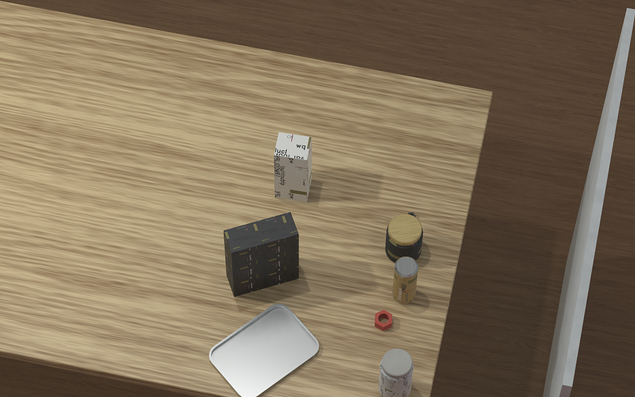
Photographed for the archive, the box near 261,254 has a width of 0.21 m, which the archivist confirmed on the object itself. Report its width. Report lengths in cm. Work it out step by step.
Actual size = 21.0 cm (given)
Answer: 21.0 cm
